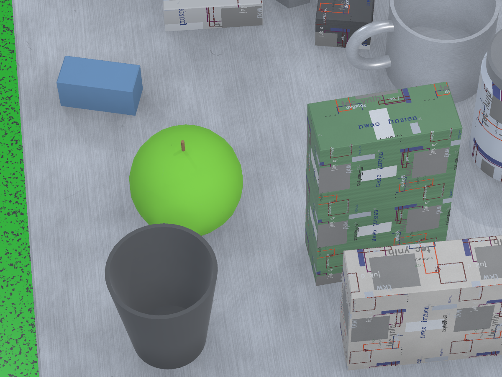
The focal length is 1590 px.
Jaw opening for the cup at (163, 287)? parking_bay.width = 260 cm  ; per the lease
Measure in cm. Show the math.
Distance ≈ 106.8 cm
Edge pixels: (106, 285), (211, 304)
Size in pixels = √((211 - 106)² + (304 - 285)²) = 107 px
Actual size = distance · size in pixels / focal length = 106.8 · 107 / 1590 = 7.2 cm
